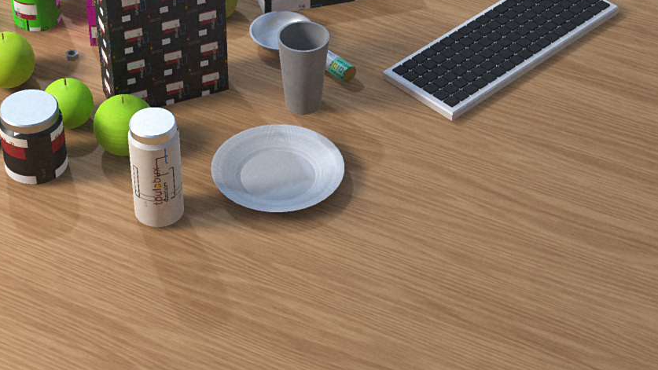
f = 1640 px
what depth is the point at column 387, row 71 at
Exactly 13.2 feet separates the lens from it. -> 13.2 feet
